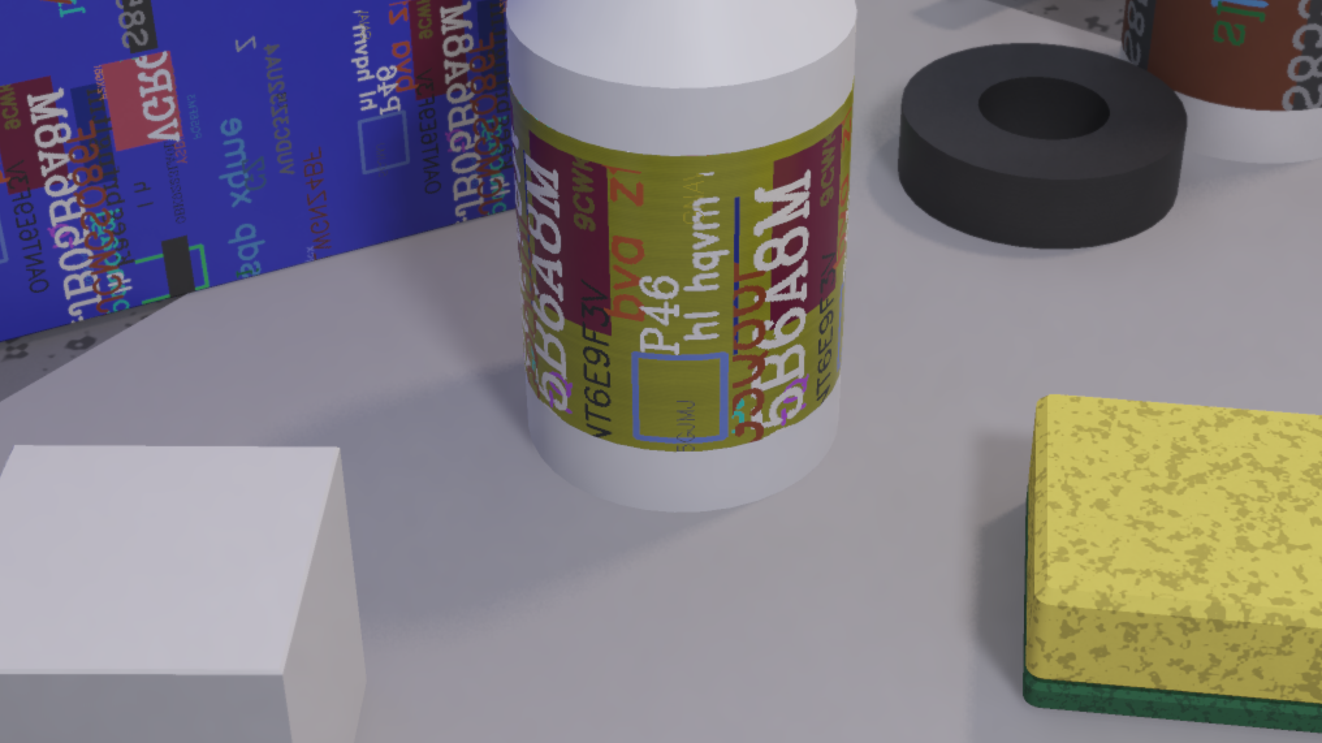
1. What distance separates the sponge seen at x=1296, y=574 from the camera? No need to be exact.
37 cm
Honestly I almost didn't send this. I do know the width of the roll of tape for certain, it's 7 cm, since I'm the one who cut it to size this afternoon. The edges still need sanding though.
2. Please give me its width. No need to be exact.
7 cm
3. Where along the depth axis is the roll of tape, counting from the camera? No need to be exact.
52 cm
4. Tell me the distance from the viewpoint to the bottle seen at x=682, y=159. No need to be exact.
39 cm
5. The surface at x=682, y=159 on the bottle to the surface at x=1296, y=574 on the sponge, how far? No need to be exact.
13 cm
